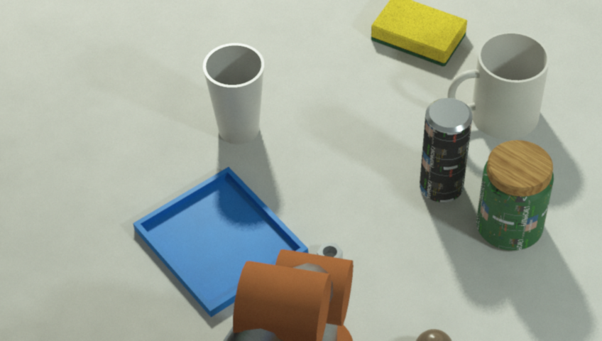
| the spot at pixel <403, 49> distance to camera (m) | 1.7 |
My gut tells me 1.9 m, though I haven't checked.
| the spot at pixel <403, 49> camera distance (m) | 1.7 |
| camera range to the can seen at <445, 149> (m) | 1.46 |
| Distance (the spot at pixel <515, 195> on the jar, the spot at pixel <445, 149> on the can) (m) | 0.1 |
